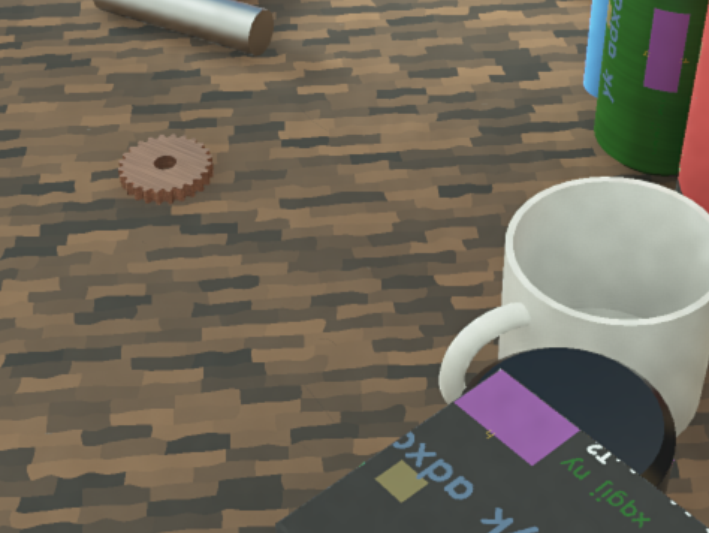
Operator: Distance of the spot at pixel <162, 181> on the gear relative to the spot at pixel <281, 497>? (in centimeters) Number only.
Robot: 21
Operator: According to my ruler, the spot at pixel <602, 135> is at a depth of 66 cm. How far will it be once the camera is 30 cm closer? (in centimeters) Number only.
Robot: 36
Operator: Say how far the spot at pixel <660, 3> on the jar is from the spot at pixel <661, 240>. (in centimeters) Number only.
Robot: 12
